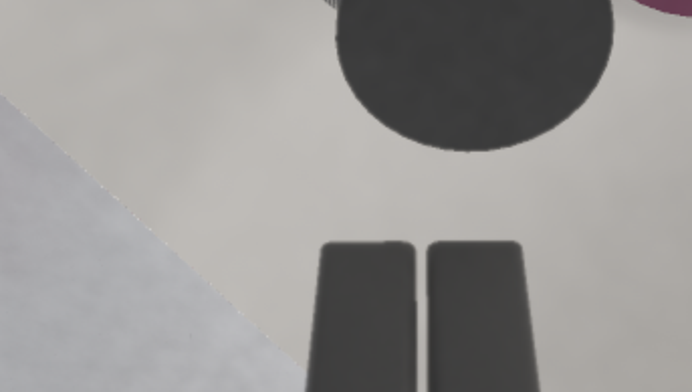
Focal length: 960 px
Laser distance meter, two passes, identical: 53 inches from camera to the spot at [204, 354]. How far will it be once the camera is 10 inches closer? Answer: 43 inches
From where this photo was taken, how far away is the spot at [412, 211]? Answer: 9.9 inches
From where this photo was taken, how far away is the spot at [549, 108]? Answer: 3.1 inches
